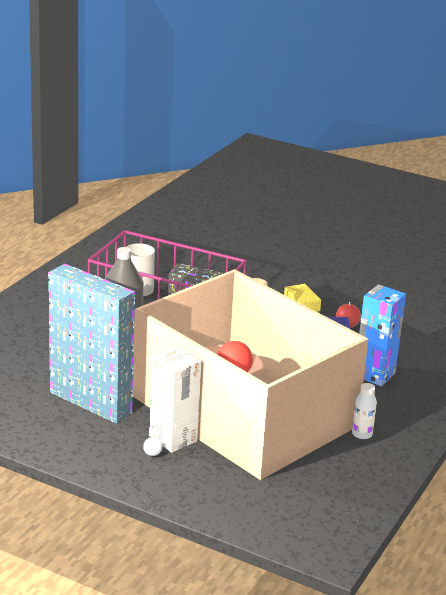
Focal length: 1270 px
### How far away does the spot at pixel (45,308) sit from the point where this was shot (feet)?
10.3 ft

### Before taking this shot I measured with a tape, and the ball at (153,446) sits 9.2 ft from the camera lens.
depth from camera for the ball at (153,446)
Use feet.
9.2 ft

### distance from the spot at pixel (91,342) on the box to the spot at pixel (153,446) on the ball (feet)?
0.9 ft

